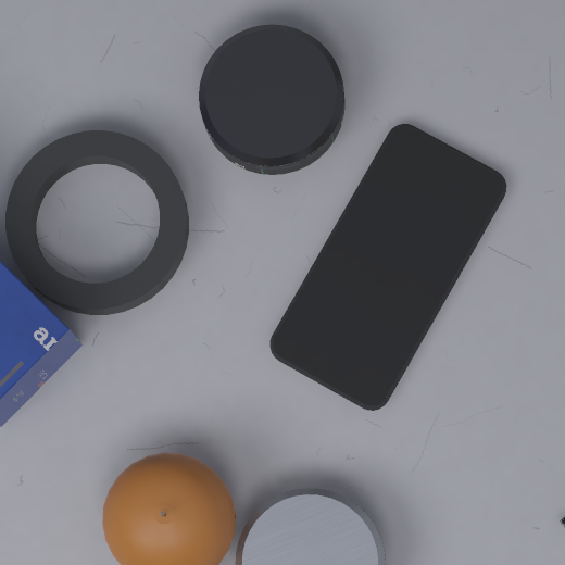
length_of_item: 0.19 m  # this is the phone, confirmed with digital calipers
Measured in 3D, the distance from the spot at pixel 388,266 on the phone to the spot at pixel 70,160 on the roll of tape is 0.23 m.
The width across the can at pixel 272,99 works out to 0.1 m.
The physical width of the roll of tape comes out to 0.13 m.
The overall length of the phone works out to 0.19 m.
